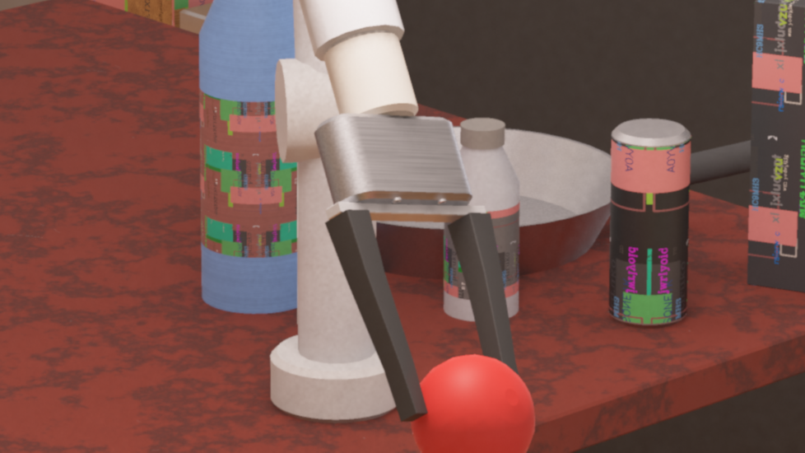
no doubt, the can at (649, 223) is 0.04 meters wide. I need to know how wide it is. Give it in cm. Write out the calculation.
Physical size = 4.0 cm (as stated)
There's nothing to calculate: the width is 4.0 cm.
